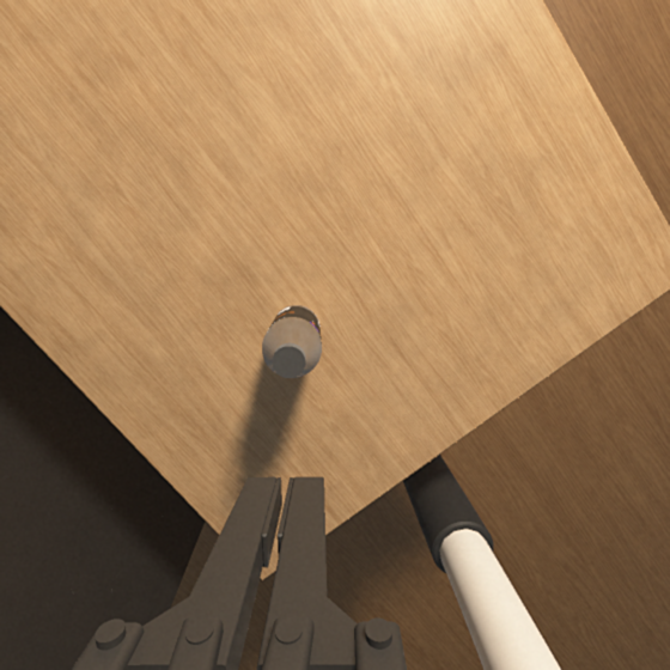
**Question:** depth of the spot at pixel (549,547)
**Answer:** 155.5 cm.

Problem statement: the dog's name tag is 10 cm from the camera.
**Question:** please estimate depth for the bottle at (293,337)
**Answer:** 40.2 cm.

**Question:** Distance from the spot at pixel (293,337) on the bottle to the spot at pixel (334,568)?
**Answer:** 140.8 cm.

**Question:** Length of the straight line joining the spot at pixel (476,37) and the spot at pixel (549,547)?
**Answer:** 167.3 cm.

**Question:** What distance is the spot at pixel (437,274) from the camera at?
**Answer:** 54.3 cm.

